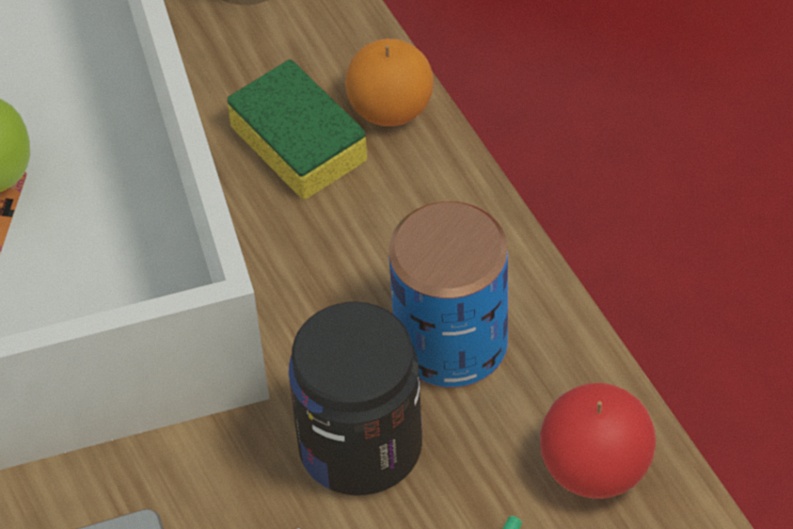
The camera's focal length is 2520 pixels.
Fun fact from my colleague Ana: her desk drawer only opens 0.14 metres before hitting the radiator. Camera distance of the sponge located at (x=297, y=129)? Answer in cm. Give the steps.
True span ≈ 9.3 cm
Endpoints: (251, 82), (343, 175)
Span in the image = √((343 − 251)² + (175 − 82)²) = 131 px
Depth = focal length × true span / span in the image = 2520 × 9.3 / 131 = 178.9 cm
